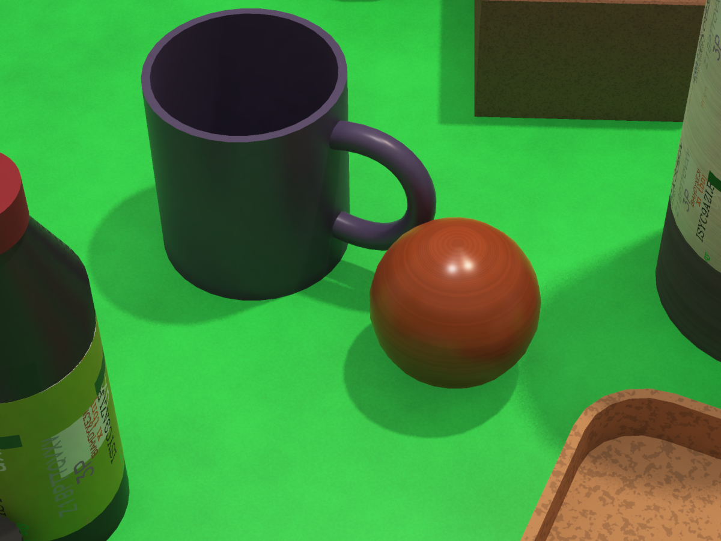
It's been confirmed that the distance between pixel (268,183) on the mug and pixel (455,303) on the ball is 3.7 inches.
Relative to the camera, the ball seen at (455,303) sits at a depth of 24.1 inches.
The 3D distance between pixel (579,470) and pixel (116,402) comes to 7.5 inches.
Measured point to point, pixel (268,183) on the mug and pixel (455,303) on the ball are 3.7 inches apart.
